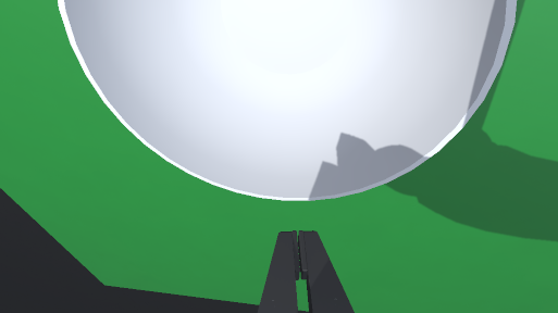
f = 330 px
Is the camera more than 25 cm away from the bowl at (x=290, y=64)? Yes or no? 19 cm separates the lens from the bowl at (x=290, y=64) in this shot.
No

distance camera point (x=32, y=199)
35.5 cm

